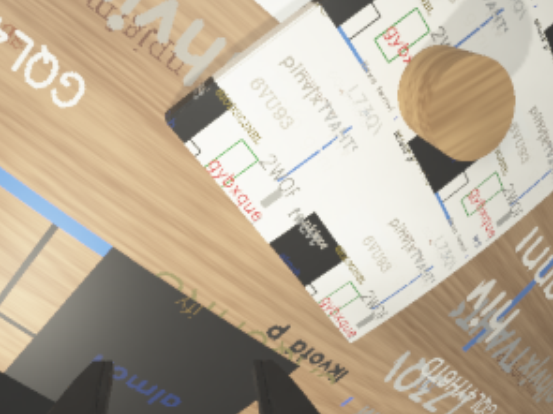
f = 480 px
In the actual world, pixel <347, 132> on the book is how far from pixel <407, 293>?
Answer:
Approx. 9.4 cm.
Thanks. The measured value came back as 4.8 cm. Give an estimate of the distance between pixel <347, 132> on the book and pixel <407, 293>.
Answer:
4.8 cm.
